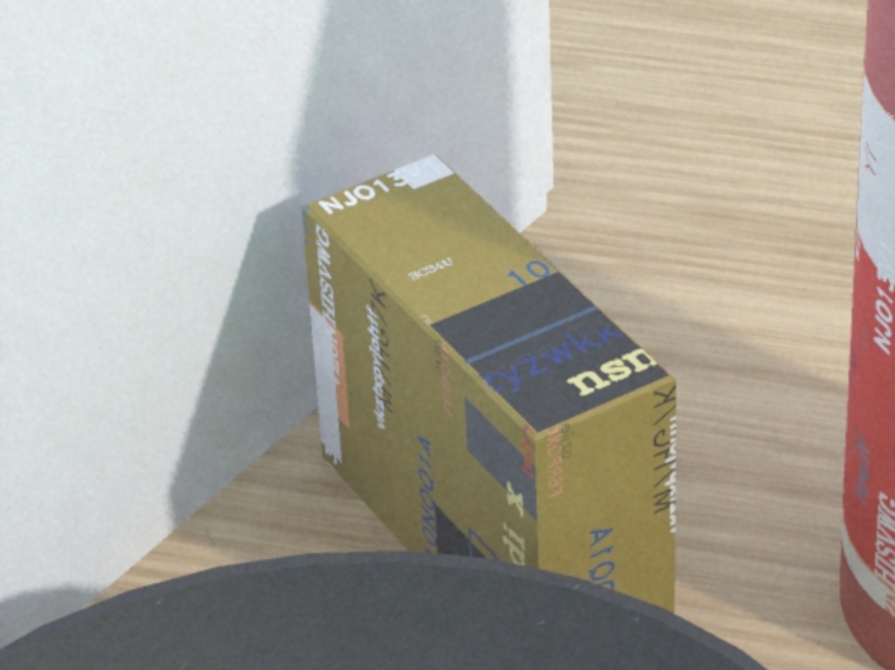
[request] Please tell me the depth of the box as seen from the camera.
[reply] 60 cm
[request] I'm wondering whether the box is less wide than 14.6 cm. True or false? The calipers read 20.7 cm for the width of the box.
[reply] false
